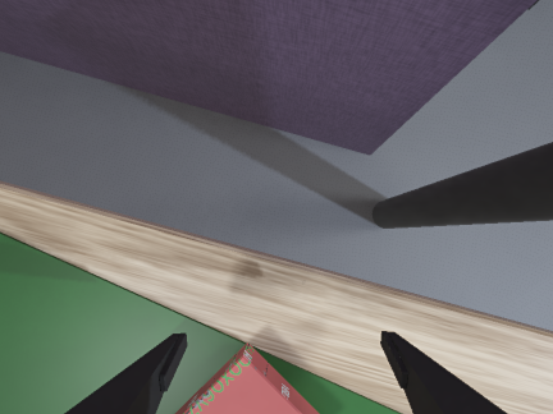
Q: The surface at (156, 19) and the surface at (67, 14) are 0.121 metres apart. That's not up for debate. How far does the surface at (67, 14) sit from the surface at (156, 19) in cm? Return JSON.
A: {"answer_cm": 12.1}
